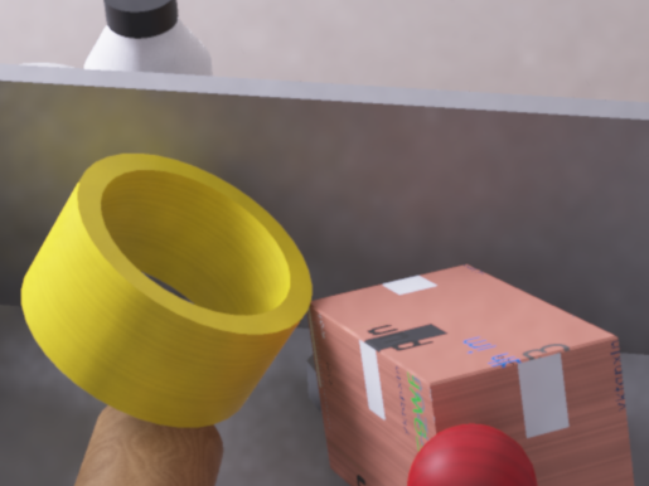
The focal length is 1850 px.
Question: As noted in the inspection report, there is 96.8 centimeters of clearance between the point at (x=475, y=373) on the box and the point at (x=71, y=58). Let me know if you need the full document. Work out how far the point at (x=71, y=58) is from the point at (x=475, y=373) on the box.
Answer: 96.8 centimeters.

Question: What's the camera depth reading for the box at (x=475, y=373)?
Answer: 80 centimeters.

